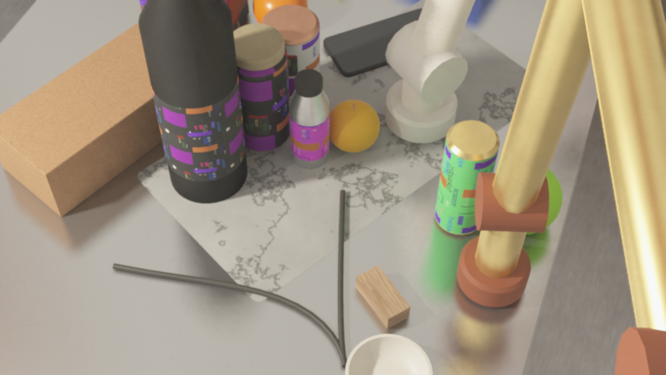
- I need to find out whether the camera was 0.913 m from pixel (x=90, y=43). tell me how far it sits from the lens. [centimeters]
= 120.6
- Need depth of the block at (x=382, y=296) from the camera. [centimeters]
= 95.3
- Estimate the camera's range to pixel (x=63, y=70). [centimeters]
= 117.5
